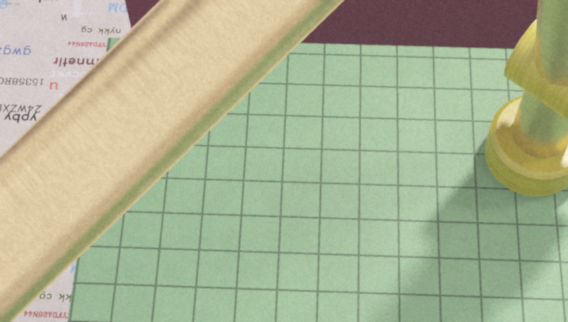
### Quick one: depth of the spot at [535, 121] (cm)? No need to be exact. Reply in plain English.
It's about 77 centimetres away.

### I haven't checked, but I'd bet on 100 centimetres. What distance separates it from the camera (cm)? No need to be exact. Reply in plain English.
It's about 77 centimetres away.

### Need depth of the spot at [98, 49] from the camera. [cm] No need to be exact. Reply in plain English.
The depth is 176 centimetres.

